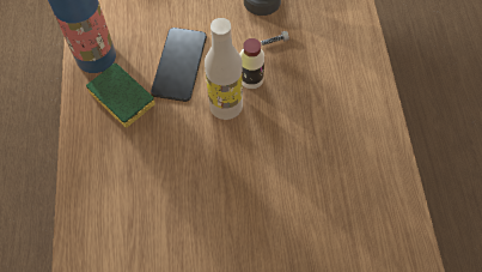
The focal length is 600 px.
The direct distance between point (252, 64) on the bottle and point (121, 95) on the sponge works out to 240mm.
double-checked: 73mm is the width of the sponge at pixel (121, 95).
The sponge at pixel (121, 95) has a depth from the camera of 1057mm.
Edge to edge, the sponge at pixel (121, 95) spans 73mm.
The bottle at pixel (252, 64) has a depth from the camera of 1021mm.
